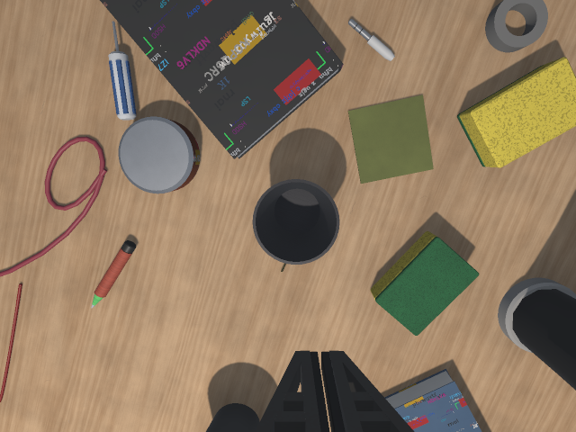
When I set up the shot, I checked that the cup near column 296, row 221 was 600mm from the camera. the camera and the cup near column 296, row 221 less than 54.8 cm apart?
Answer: no
